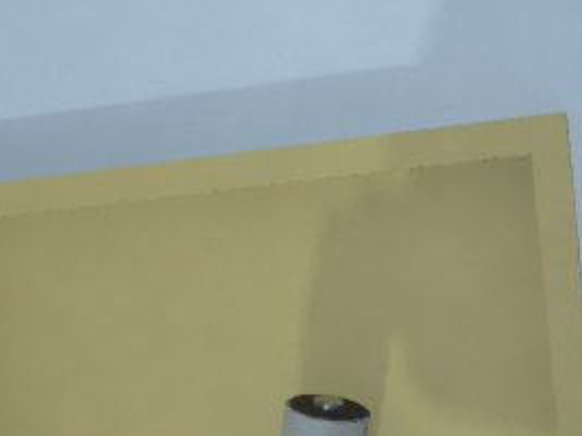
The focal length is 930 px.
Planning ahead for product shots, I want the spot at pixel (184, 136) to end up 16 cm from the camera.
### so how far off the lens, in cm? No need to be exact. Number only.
17

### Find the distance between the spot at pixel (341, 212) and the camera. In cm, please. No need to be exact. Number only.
16

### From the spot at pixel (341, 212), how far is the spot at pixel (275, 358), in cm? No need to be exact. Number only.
3

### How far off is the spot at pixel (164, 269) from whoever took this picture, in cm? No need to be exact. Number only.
17

